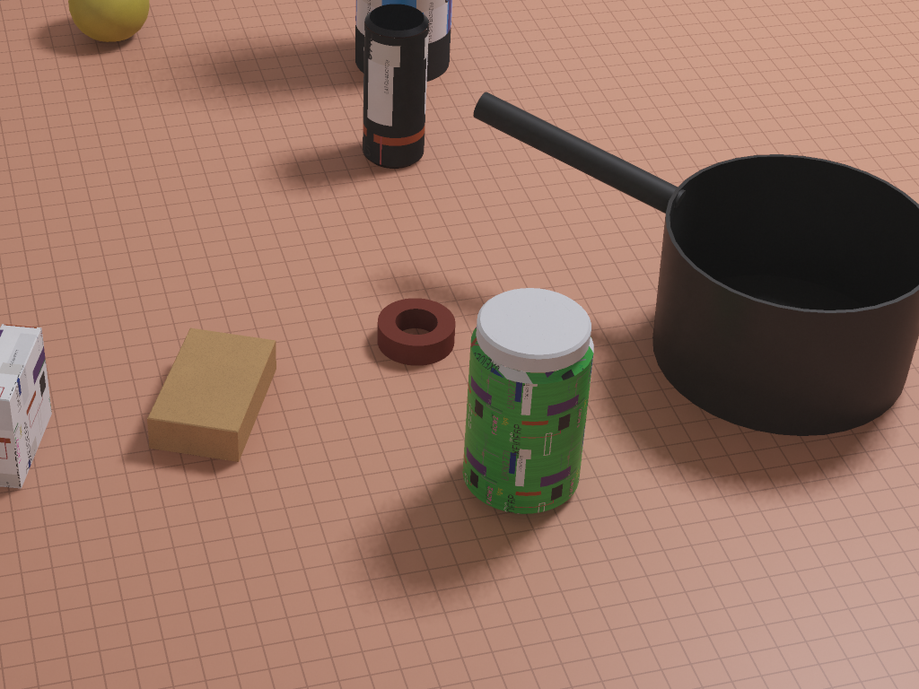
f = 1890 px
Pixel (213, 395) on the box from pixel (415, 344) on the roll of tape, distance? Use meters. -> roughly 0.16 meters
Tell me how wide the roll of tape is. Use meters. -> roughly 0.06 meters
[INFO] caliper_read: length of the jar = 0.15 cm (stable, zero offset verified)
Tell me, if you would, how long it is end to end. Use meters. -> That 0.15 cm doesn't fit this picture. I'd estimate 0.15 meters.
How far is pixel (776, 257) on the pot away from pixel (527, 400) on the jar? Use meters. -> roughly 0.37 meters
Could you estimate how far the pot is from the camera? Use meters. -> roughly 1.51 meters
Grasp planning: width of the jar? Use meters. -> roughly 0.08 meters
